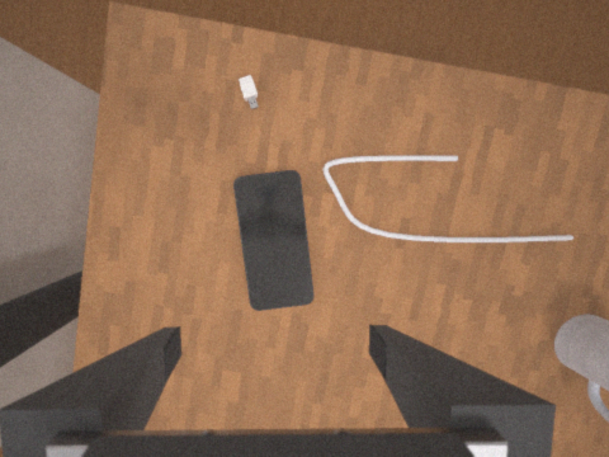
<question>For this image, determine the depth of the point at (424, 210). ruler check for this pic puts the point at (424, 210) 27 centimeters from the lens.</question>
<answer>27 centimeters</answer>
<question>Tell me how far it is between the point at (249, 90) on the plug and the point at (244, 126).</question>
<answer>2.7 centimeters</answer>
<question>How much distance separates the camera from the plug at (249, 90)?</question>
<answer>23.2 centimeters</answer>
